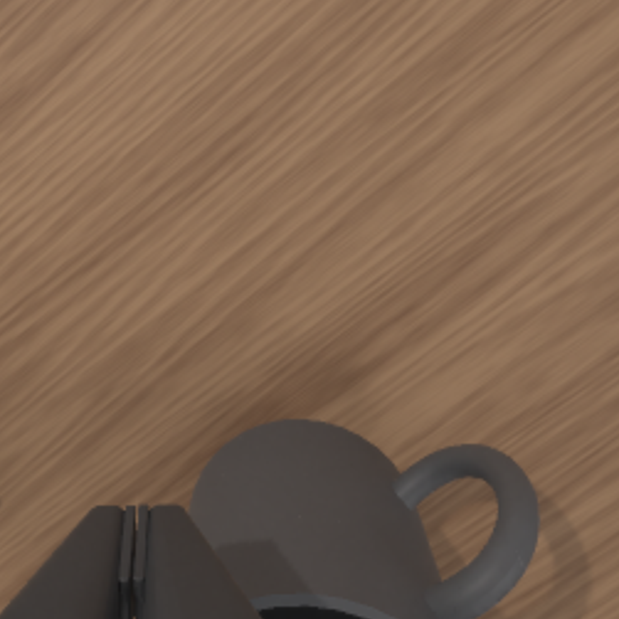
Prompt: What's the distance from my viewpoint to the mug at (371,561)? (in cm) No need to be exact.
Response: Estimated at 20 centimeters.

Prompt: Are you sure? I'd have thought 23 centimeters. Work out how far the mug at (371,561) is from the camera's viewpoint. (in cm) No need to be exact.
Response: Estimated at 20 centimeters.

